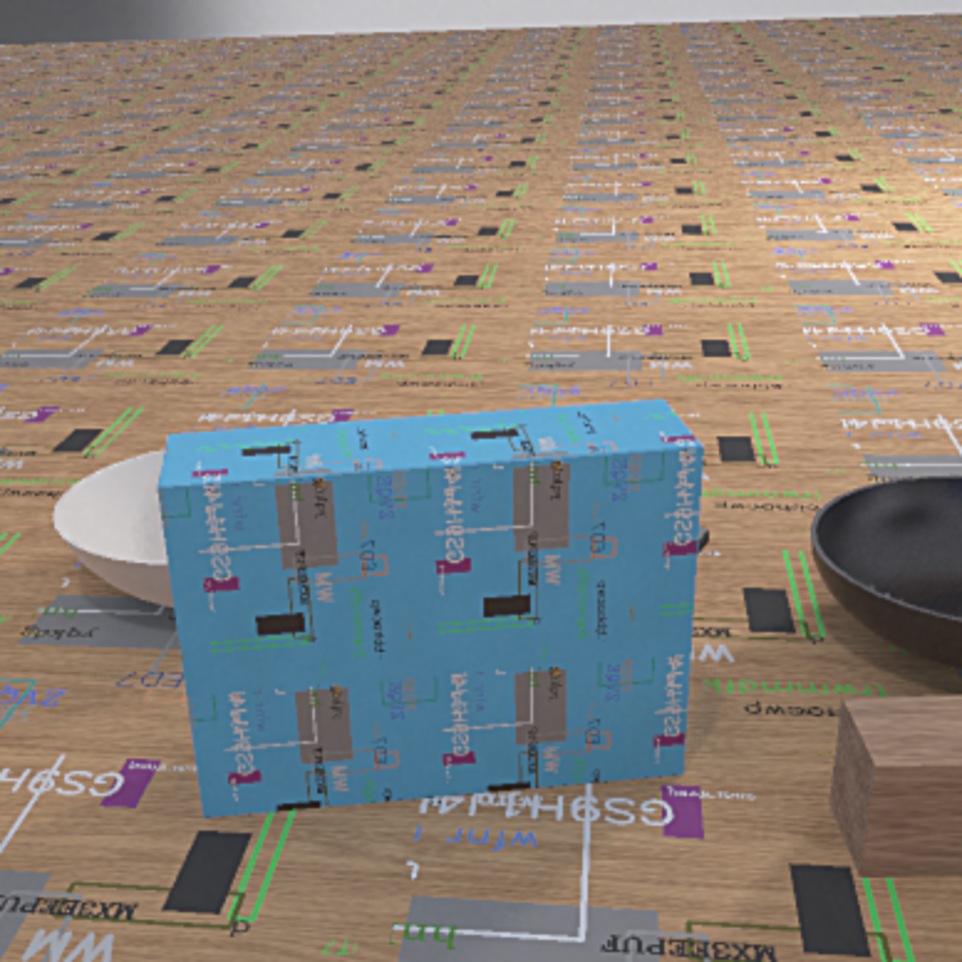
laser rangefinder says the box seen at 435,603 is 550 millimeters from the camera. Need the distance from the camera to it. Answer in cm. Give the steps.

Distance from the camera: about 55.0 cm, as given
So the depth is 55.0 cm.
